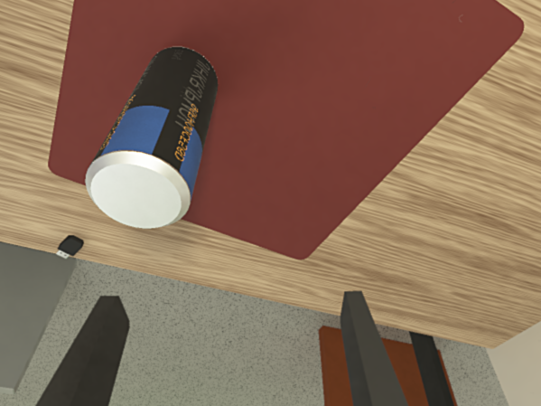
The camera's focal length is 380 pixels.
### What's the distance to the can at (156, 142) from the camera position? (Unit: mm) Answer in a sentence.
Its depth is about 189 millimeters.

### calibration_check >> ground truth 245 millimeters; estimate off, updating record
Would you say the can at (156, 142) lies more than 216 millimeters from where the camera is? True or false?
True.

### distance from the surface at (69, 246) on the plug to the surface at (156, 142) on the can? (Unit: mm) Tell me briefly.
Straight line: 381 millimeters.

